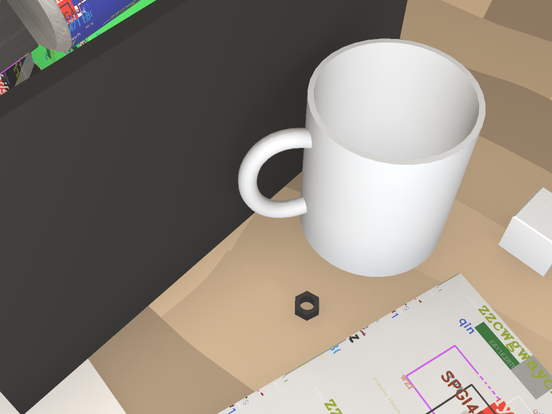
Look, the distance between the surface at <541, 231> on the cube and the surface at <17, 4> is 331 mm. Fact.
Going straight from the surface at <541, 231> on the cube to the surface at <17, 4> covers 331 mm.
